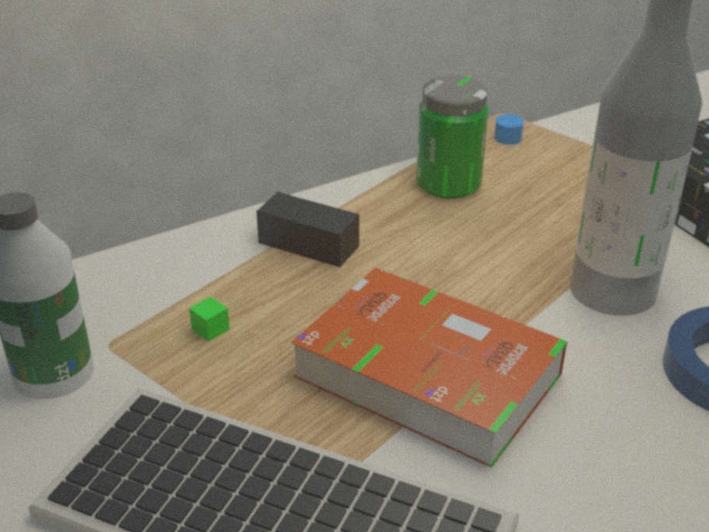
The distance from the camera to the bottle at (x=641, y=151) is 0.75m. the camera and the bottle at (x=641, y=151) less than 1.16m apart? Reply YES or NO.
YES
